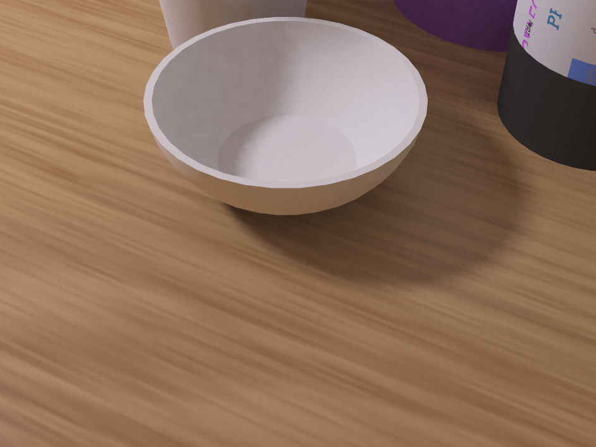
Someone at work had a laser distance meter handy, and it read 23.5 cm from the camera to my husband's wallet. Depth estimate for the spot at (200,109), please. 34.4 cm.
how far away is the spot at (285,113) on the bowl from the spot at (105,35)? 10.8 cm.
